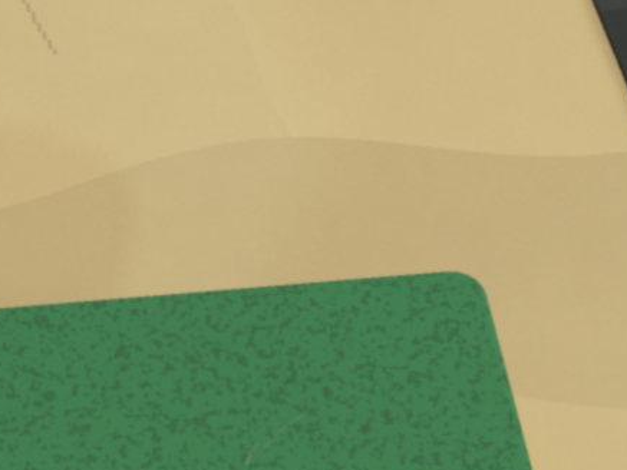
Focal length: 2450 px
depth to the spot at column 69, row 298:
0.315 meters
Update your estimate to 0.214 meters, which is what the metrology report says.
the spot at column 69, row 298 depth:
0.214 meters
